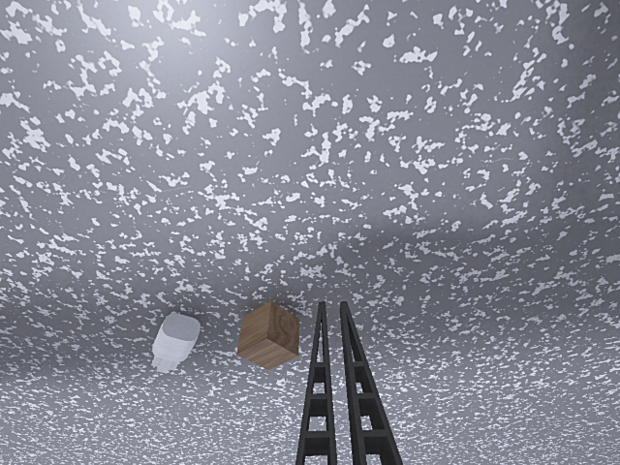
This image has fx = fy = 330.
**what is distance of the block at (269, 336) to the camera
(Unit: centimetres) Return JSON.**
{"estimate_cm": 13.5}

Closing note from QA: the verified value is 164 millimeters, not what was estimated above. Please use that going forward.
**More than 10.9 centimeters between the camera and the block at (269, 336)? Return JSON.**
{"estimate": true}

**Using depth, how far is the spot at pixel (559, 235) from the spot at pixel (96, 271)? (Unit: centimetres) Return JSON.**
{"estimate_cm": 21.7}

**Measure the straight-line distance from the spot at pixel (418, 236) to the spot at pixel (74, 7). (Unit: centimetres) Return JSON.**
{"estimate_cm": 14.2}

